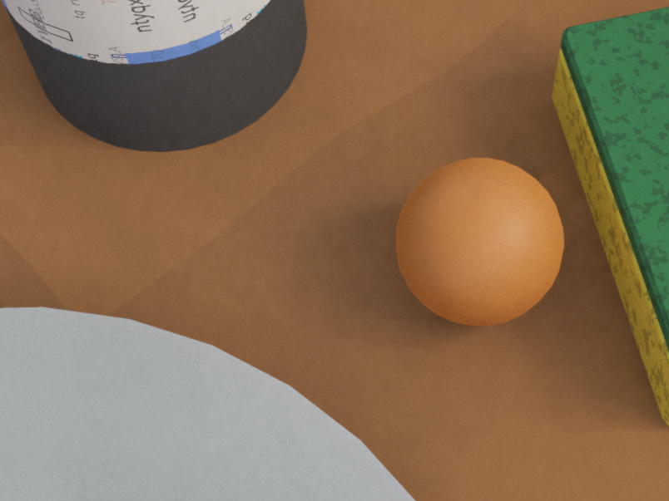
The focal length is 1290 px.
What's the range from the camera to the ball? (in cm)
approximately 28.5 centimeters
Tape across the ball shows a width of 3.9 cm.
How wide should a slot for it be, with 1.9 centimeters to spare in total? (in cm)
5.8 centimeters
